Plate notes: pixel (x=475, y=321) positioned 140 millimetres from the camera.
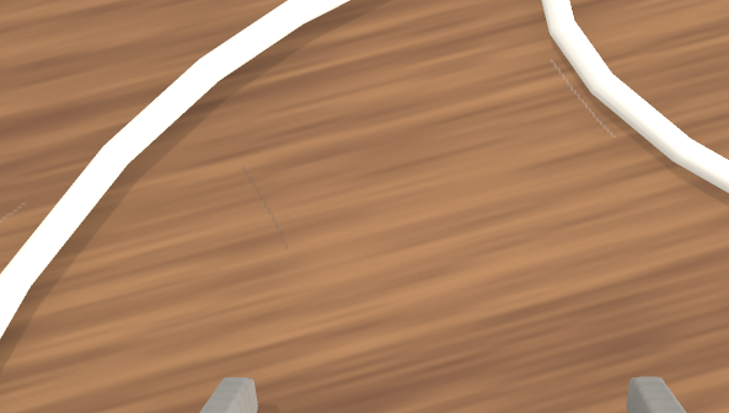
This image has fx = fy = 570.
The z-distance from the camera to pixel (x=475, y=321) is 140 millimetres.
